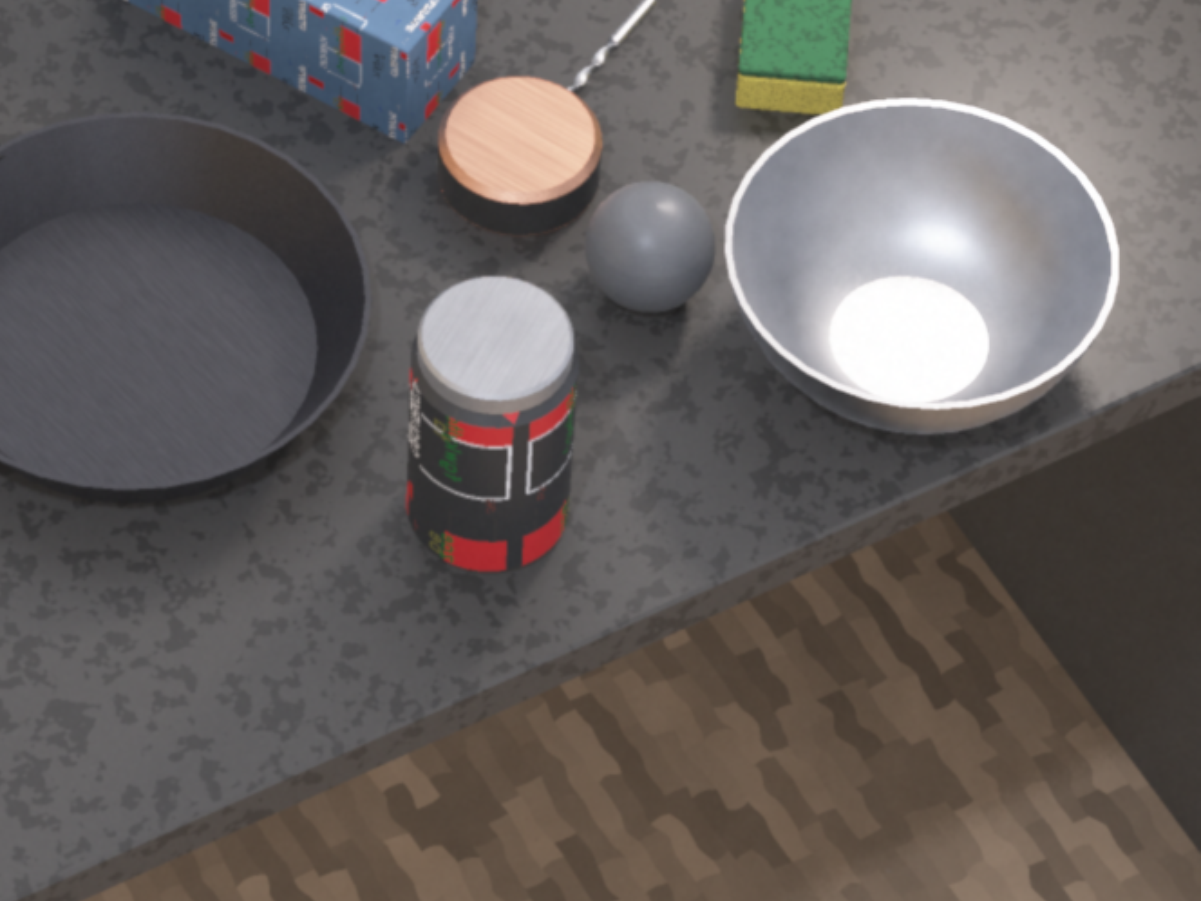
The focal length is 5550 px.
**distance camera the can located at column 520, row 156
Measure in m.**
roughly 2.86 m

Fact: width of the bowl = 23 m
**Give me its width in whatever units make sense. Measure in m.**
That 23 m doesn't fit this picture. I'd estimate 0.19 m.

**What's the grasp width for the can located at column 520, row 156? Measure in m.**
roughly 0.08 m

